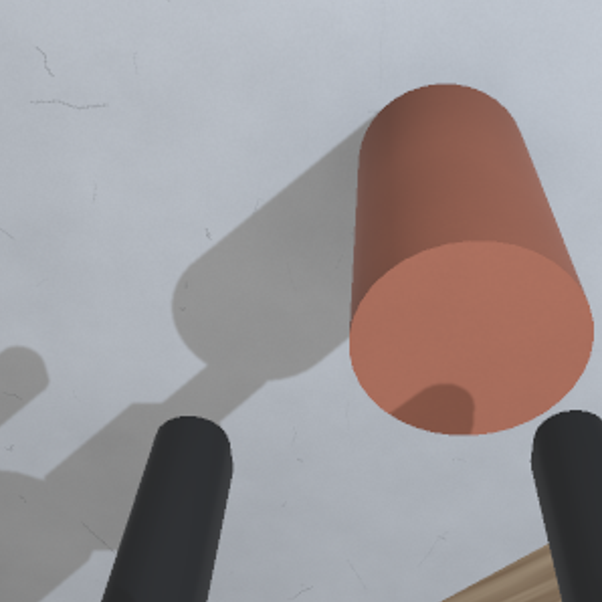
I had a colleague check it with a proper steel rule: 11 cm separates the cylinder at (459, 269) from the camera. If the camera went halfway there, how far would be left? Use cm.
5.5 cm
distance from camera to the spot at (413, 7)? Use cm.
about 15.3 cm
